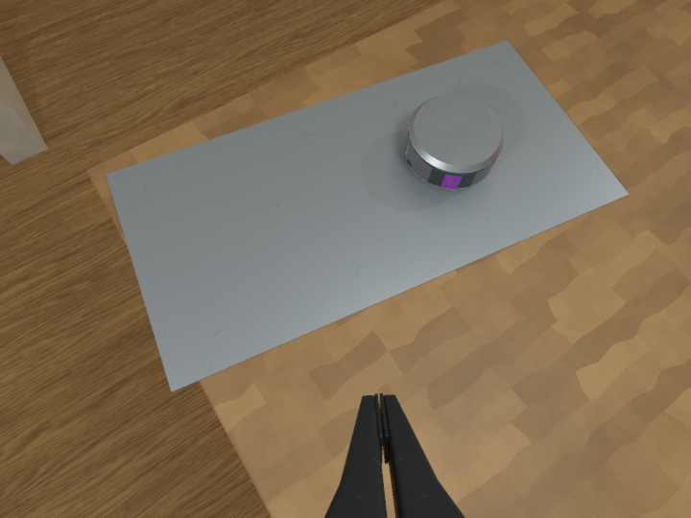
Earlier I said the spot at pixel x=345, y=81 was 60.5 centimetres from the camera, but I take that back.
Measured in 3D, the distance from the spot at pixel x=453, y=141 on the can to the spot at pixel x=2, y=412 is 134.8 centimetres.
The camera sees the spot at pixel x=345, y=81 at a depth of 47.1 centimetres.
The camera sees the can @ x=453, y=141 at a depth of 40 centimetres.
